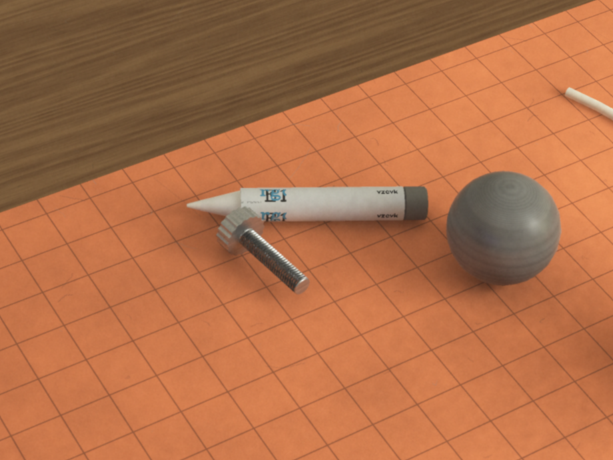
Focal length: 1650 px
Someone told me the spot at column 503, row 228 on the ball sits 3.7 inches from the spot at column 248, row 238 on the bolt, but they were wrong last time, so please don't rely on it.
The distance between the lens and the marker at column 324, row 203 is 33.3 inches.
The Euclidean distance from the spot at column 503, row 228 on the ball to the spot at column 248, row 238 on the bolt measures 5 inches.
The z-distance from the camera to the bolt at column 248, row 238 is 32.4 inches.
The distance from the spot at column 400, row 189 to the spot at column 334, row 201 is 1.4 inches.
